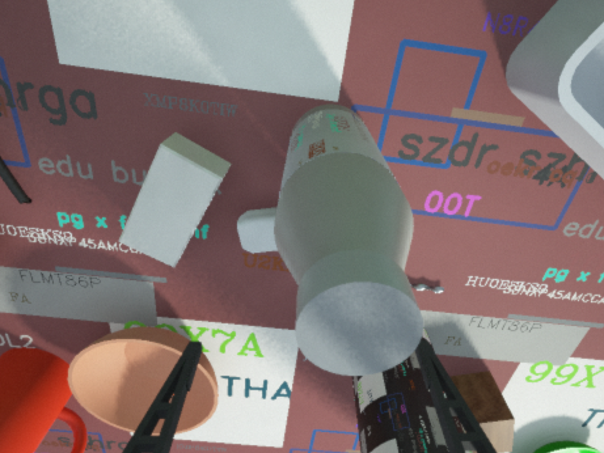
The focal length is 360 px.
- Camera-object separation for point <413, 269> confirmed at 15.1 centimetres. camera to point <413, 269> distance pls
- 15.1 centimetres
